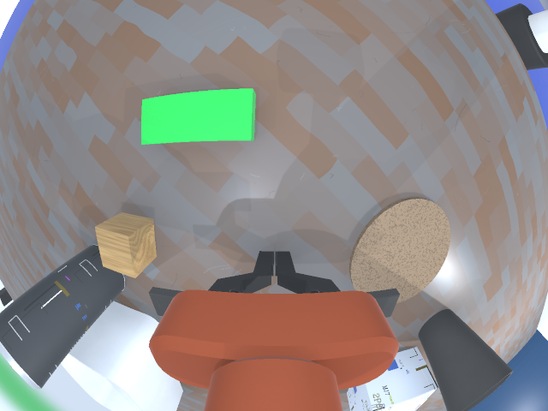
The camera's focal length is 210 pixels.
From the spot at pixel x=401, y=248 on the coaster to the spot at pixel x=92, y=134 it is 0.254 metres.
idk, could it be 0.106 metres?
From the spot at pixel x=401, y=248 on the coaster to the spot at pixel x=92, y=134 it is 0.254 metres.
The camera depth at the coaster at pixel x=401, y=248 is 0.135 metres.
